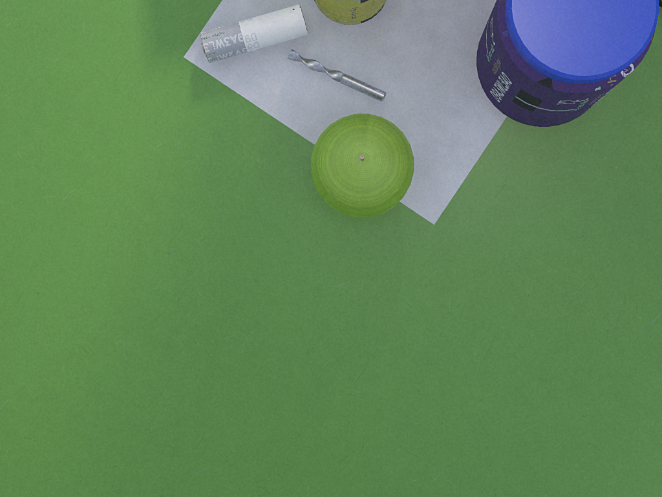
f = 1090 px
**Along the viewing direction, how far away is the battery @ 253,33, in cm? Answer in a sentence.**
I'd estimate 72.8 cm.

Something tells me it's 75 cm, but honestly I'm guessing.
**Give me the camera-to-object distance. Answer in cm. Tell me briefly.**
72.8 cm or so.

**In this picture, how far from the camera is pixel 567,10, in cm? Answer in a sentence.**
It's about 59.7 cm away.

